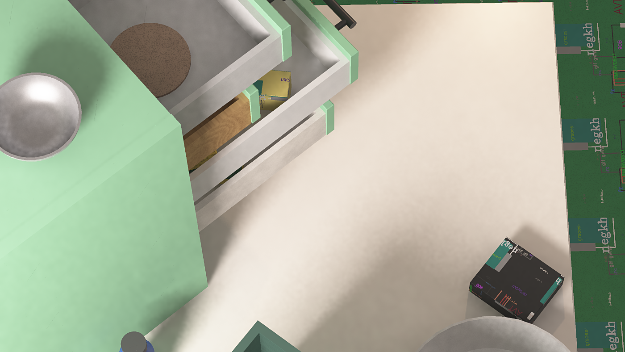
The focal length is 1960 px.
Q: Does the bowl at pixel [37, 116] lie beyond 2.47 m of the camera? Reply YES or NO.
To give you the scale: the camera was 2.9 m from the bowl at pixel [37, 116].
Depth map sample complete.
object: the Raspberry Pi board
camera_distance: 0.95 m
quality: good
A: YES.
